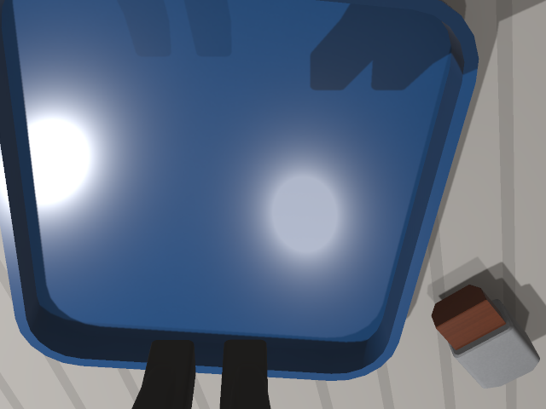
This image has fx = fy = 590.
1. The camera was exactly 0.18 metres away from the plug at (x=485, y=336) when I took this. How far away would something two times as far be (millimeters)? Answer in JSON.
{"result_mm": 360}
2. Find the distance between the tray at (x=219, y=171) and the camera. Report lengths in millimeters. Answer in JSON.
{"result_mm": 159}
